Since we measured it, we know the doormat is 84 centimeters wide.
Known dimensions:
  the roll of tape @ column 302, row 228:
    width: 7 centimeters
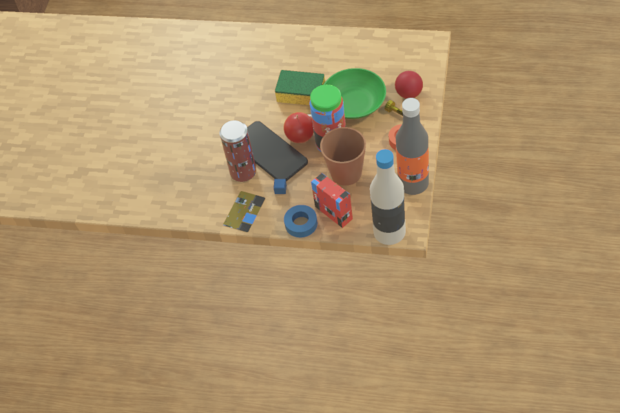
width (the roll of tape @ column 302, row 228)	7 centimeters
